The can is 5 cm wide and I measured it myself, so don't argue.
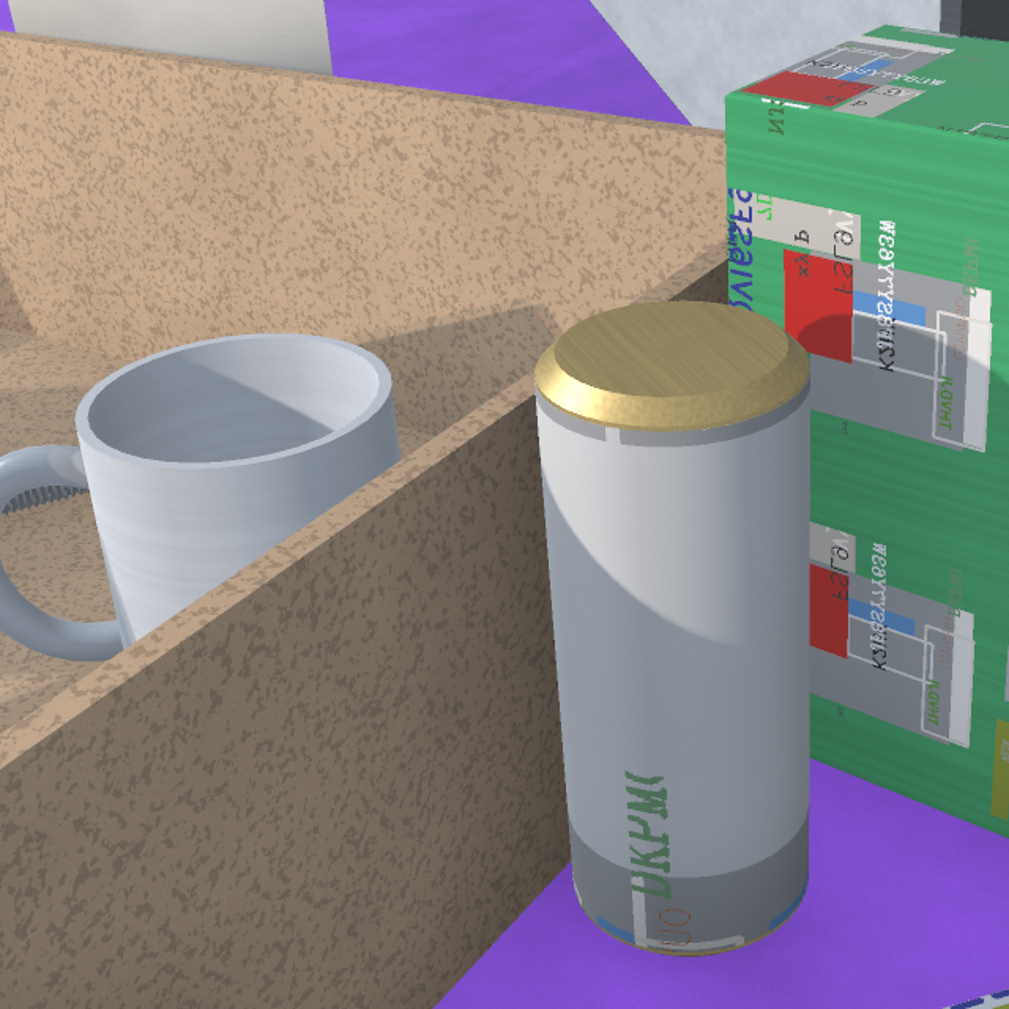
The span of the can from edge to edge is 5 cm.
